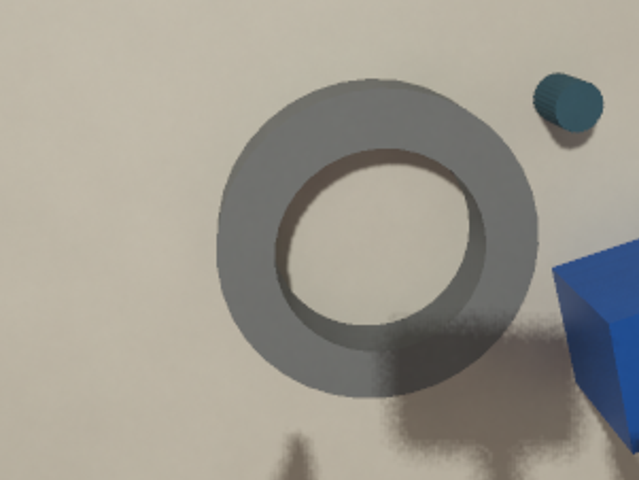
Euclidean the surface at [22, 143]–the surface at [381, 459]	0.187 meters
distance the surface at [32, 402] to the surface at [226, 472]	0.081 meters
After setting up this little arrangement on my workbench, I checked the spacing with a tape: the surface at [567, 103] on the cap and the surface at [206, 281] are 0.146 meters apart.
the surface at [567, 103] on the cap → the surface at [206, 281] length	0.146 meters
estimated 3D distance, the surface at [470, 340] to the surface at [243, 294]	0.087 meters
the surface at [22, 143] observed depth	0.294 meters
